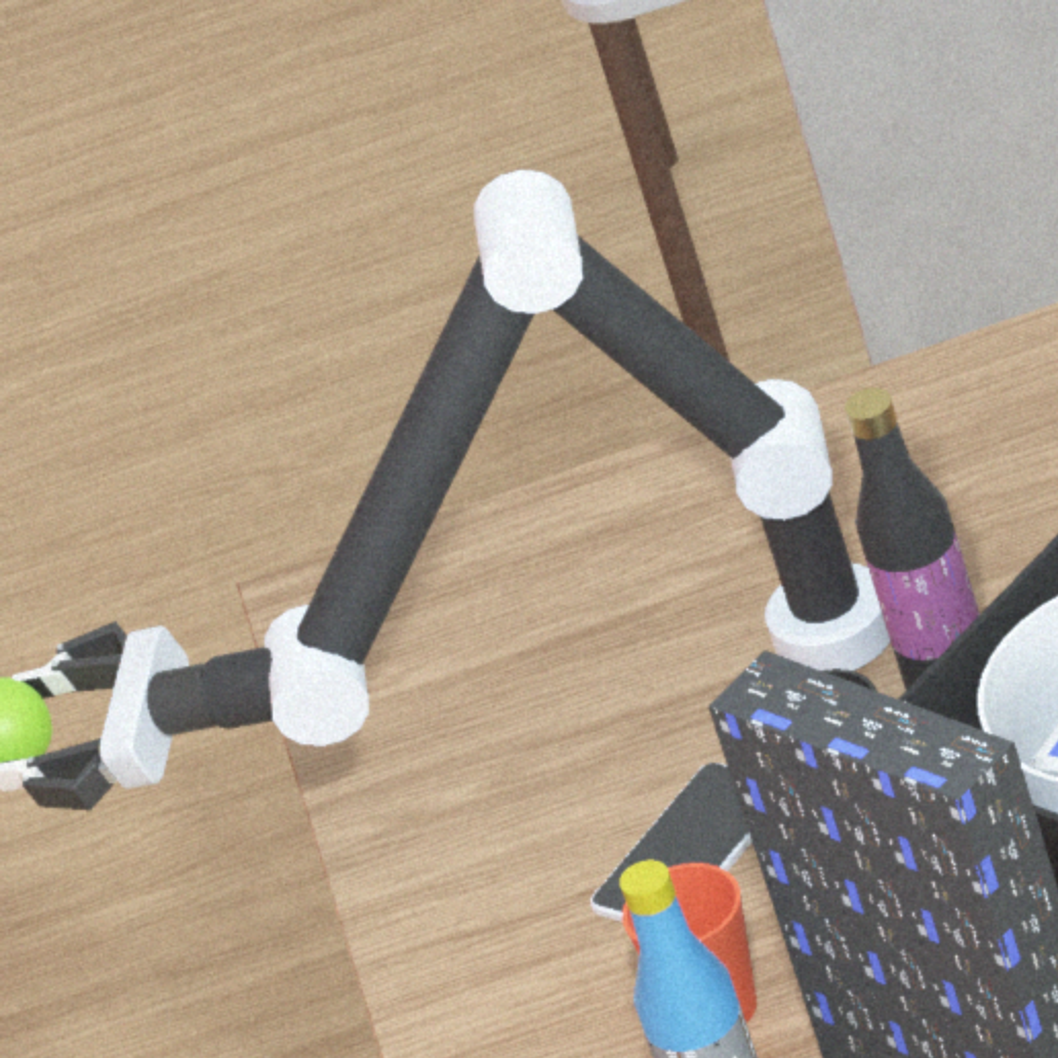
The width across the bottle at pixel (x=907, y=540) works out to 0.06 m.
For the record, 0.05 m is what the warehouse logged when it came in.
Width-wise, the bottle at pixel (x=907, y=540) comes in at 0.05 m.
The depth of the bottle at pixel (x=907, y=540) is 4.5 m.
